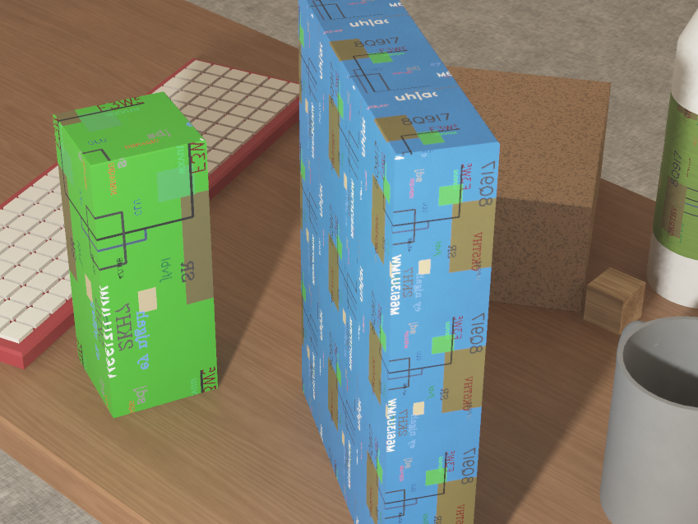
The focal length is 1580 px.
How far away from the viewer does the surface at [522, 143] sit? 113.5 centimeters
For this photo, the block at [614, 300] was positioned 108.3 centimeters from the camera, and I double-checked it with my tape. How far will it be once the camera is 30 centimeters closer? 78.3 centimeters
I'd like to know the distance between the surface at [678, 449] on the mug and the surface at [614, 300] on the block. 22.3 centimeters
